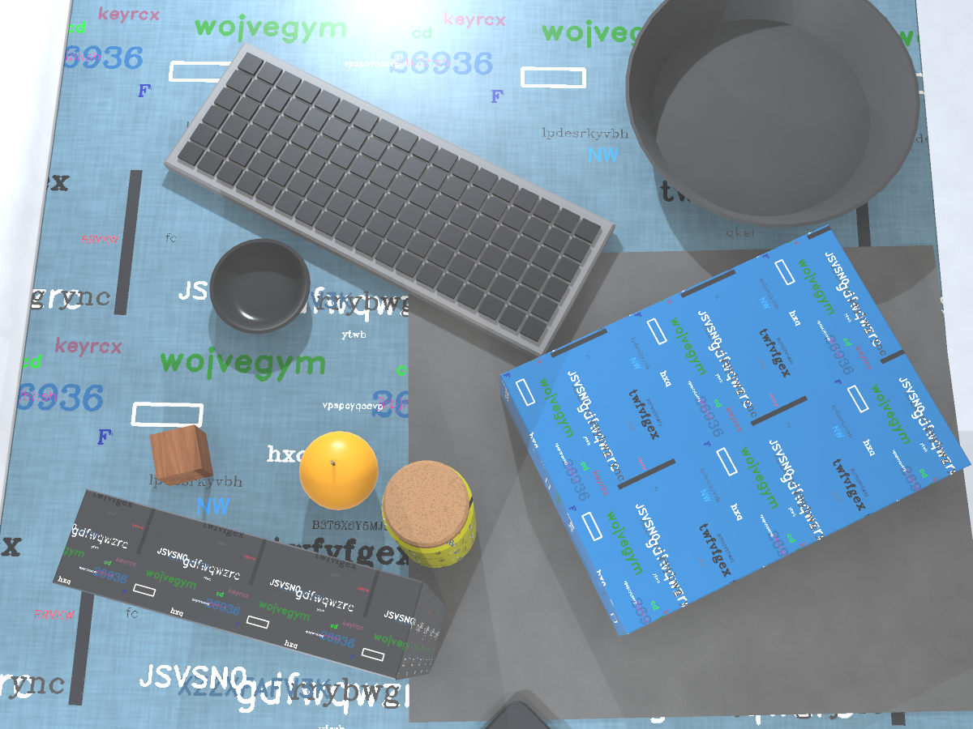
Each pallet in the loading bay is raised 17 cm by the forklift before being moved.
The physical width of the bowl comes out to 8 cm.
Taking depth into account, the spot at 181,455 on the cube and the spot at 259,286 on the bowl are 15.6 cm apart.
